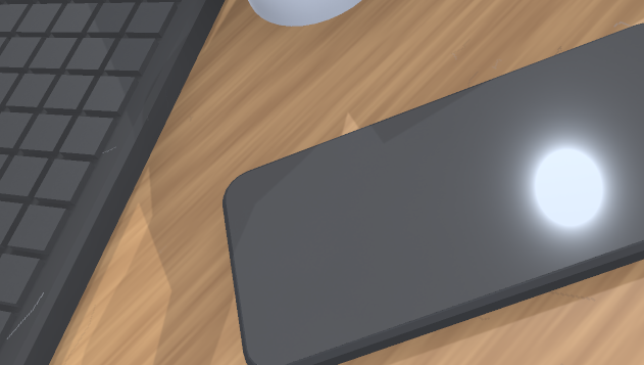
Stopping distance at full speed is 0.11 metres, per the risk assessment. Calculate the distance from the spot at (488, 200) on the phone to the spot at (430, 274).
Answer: 0.028 metres
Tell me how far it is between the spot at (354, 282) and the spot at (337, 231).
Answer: 0.019 metres
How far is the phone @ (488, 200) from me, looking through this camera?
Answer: 0.228 metres
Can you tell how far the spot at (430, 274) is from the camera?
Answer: 0.221 metres
